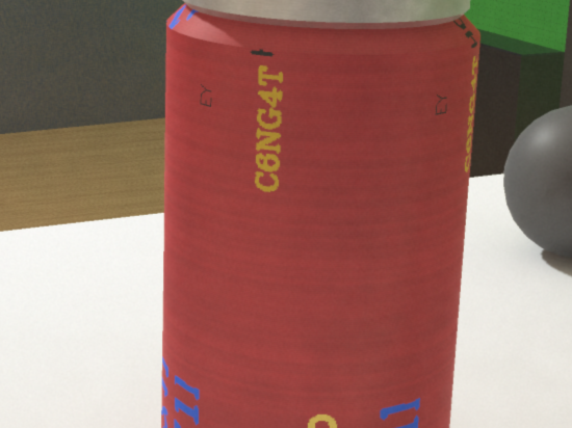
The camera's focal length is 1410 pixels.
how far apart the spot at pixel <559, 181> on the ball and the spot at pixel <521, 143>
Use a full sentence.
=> The segment joining the spot at pixel <559, 181> on the ball and the spot at pixel <521, 143> has a length of 0.028 m.
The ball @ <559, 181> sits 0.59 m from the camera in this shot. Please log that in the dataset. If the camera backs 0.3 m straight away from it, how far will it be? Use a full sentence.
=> That would be 0.89 m.
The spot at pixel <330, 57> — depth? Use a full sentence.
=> The camera is separated from the spot at pixel <330, 57> by 0.335 m.
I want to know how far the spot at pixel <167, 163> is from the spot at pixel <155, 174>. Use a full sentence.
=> Taking depth into account, the spot at pixel <167, 163> and the spot at pixel <155, 174> are 3.307 m apart.
